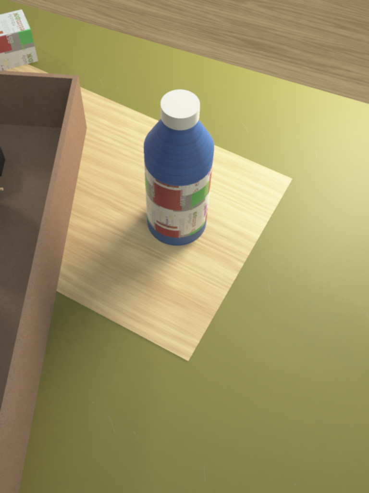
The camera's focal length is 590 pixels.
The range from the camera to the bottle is 473 mm.
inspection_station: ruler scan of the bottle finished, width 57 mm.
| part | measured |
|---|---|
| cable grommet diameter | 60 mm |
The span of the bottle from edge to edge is 57 mm.
